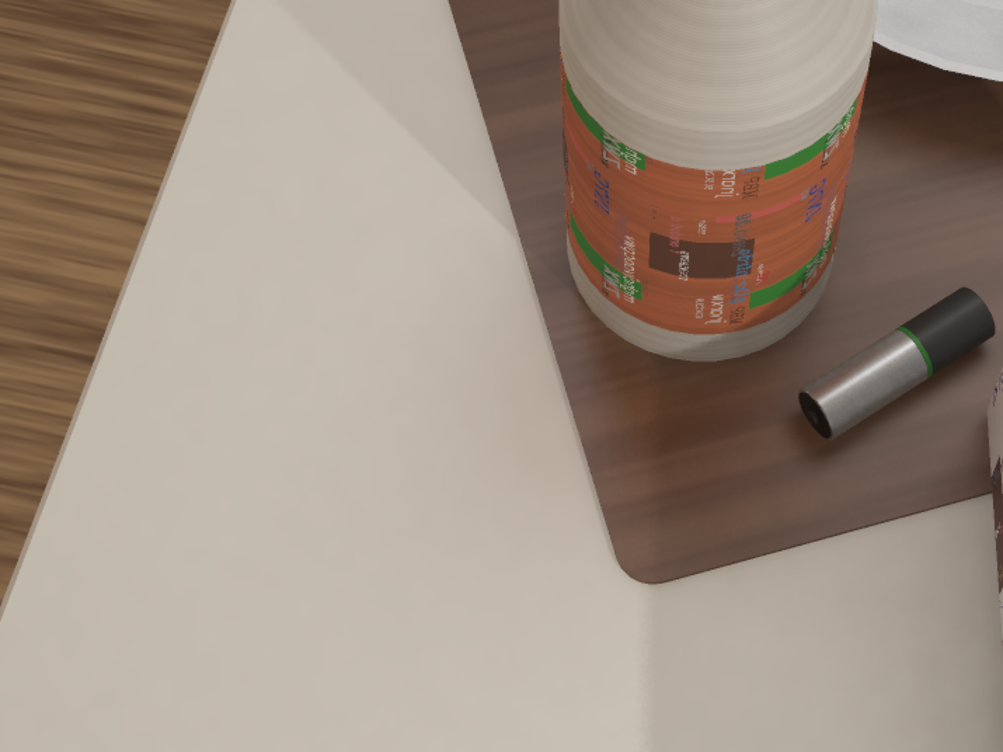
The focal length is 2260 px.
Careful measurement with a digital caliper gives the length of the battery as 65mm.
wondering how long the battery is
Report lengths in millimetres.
65
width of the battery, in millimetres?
17
